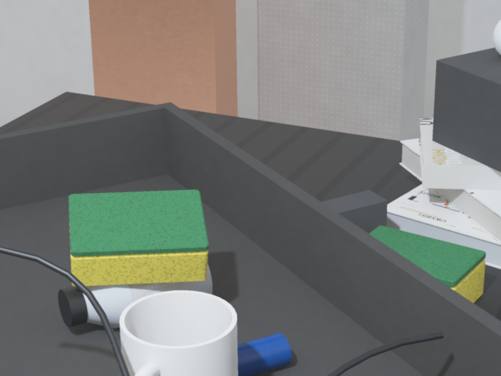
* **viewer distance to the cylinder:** 85.8cm
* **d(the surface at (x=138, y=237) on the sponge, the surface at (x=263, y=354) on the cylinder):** 12.8cm
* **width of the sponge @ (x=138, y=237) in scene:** 10.3cm
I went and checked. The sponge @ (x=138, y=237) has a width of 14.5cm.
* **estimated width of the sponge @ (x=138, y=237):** 14.5cm
